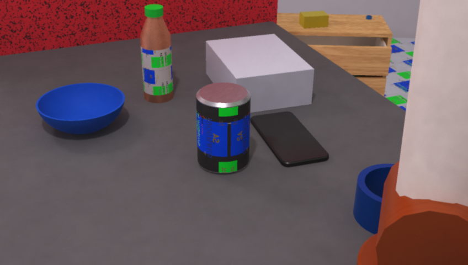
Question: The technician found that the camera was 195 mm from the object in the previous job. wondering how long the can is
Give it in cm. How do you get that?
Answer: Depth ≈ 81.3 cm
Edges: (223, 82), (223, 173)
Span in pixels = 173 - 82 = 91 px
Focal length ≈ 590 px
True span = depth · span in pixels / focal length = 81.3 · 91 / 590 = 12.5 cm
